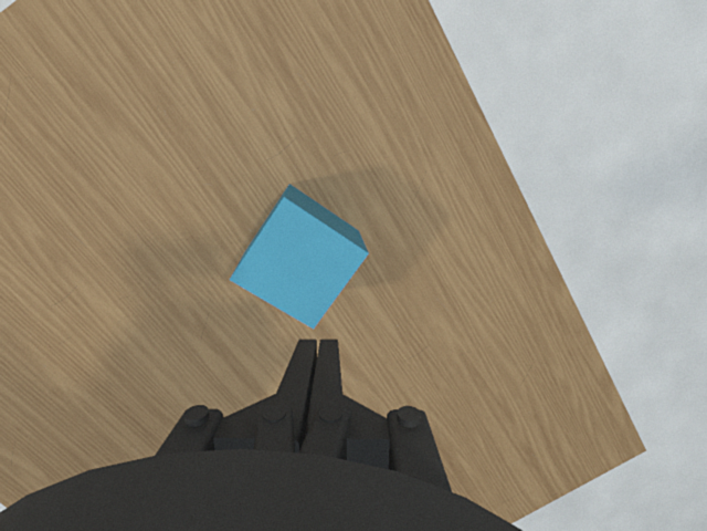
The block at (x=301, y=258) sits 0.209 metres from the camera.
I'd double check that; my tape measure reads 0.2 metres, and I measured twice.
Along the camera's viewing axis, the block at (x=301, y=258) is 0.2 metres out.
